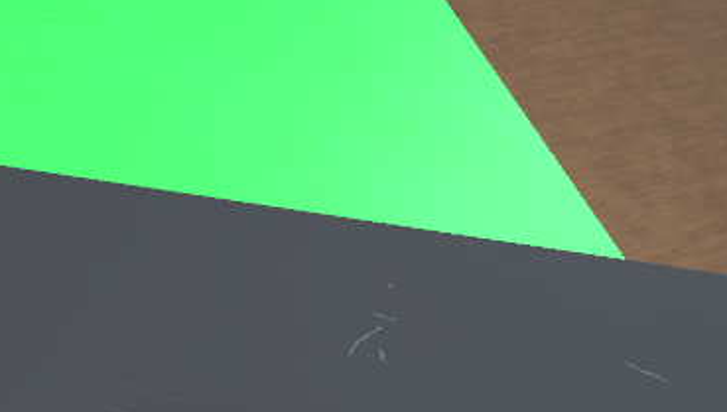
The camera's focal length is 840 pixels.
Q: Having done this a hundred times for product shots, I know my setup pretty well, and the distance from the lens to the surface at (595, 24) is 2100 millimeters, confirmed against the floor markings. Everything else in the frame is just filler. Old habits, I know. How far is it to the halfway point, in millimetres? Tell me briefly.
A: That comes to 1050 millimeters.
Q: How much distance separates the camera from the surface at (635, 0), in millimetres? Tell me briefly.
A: In camera coordinates, the surface at (635, 0) has a depth of 2227 millimeters.
